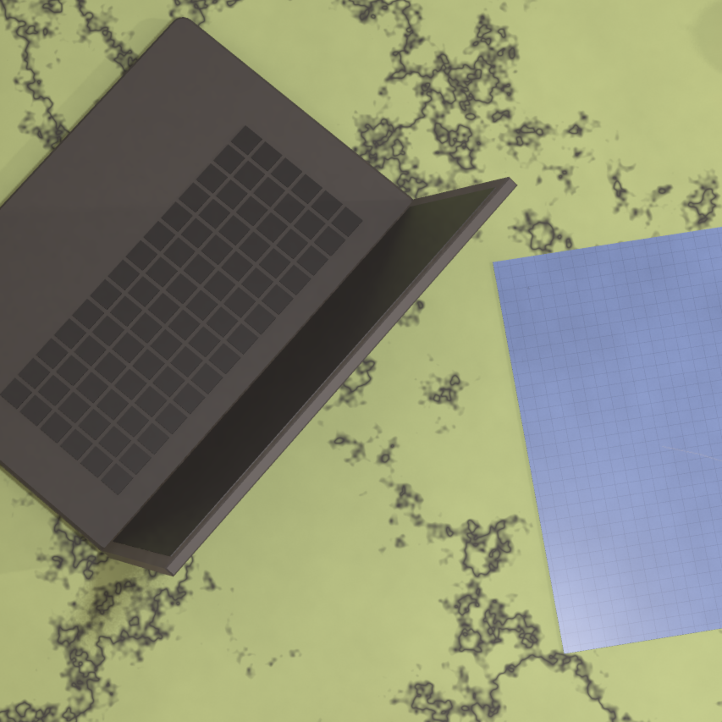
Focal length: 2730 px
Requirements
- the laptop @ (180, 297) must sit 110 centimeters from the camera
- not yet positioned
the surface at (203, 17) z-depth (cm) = 200
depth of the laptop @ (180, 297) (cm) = 193
